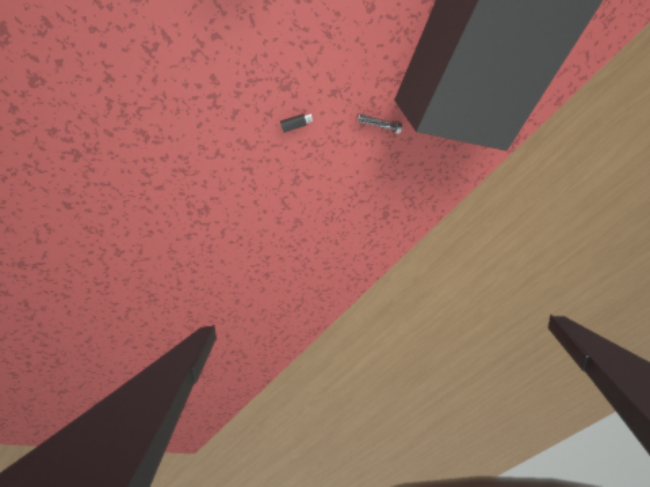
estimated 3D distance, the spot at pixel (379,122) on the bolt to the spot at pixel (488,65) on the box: 11.7 cm
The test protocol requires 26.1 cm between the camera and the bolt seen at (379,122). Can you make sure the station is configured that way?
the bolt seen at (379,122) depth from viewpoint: 43.4 cm
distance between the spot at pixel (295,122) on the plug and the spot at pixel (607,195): 182.8 cm
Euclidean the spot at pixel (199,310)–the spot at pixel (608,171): 173.4 cm
